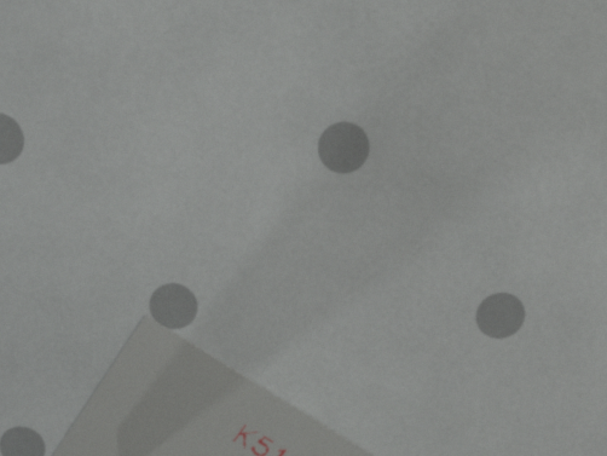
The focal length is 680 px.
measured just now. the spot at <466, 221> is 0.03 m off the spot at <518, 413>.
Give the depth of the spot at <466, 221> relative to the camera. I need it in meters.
0.09 m

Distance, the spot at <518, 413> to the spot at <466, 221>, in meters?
0.03 m

